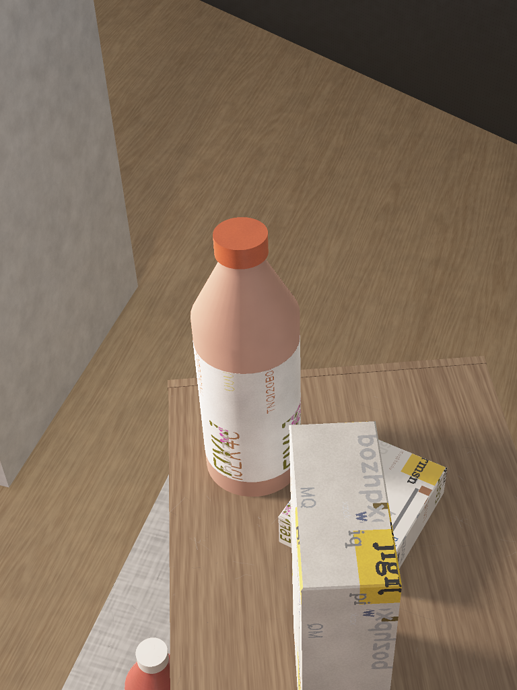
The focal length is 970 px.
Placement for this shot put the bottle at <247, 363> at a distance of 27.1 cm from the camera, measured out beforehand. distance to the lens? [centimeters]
27.1
